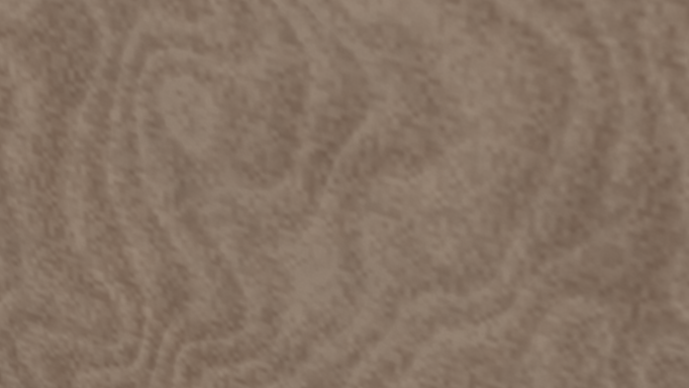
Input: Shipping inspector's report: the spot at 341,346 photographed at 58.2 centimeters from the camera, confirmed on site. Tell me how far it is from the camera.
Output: 58.2 centimeters
